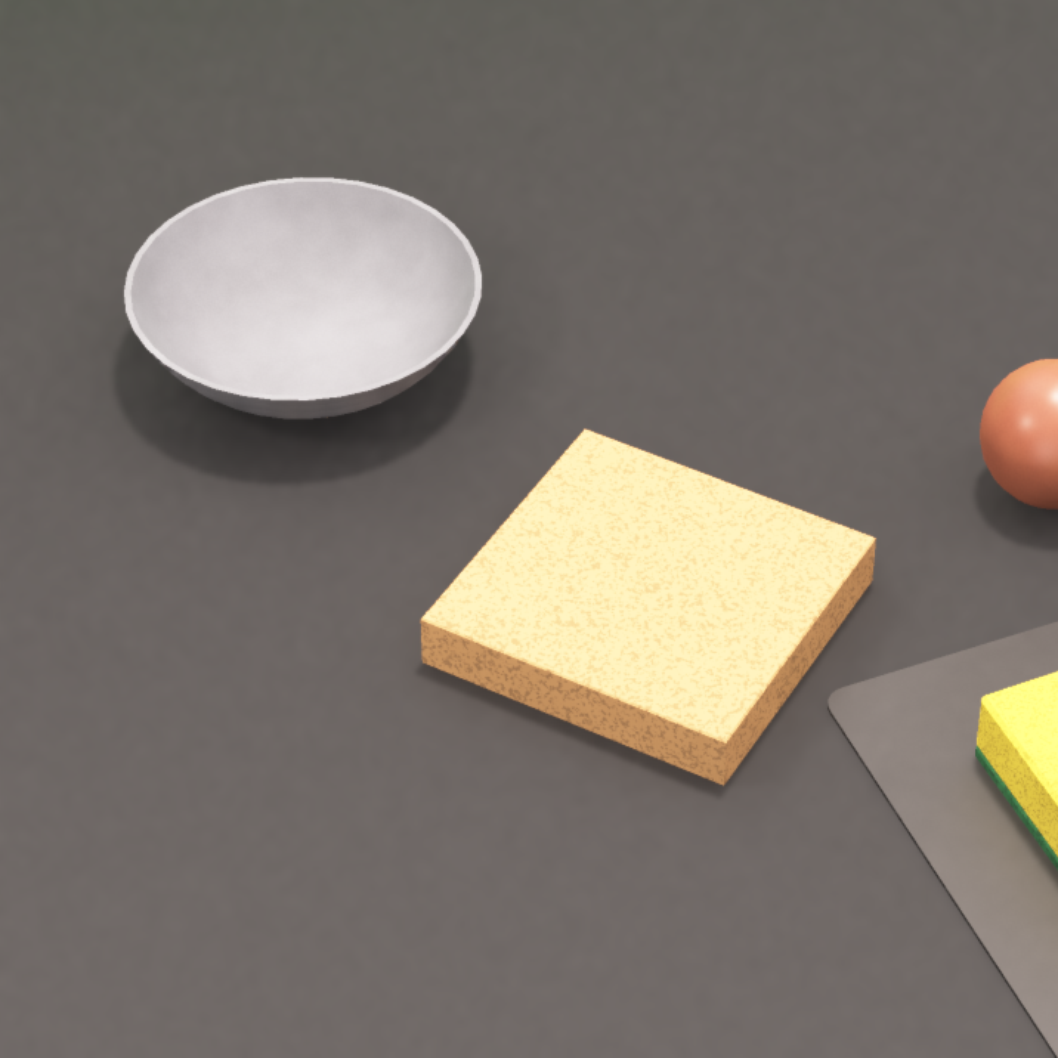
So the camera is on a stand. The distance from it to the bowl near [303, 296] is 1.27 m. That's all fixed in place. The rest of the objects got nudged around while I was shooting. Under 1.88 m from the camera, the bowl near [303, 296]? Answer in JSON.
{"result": true}
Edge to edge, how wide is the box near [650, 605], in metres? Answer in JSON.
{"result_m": 0.12}
